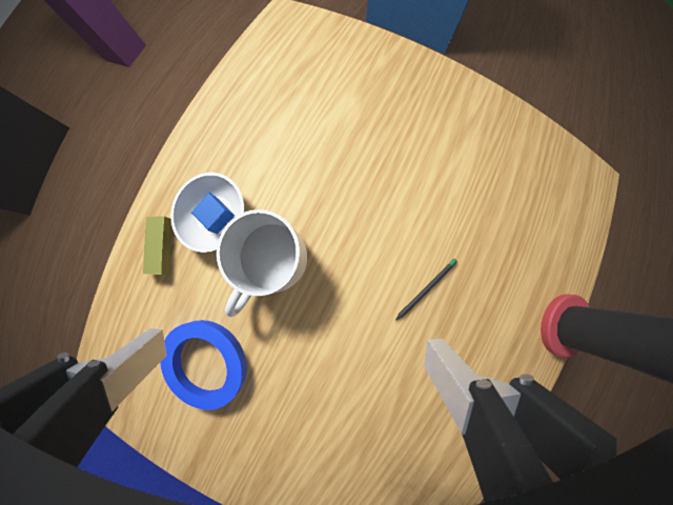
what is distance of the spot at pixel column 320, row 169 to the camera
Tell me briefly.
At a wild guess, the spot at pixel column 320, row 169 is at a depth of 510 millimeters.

Depth: 397 millimeters.

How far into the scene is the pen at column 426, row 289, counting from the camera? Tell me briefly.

I'd estimate 377 millimeters.

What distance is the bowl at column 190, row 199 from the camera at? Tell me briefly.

Approximately 382 millimeters.

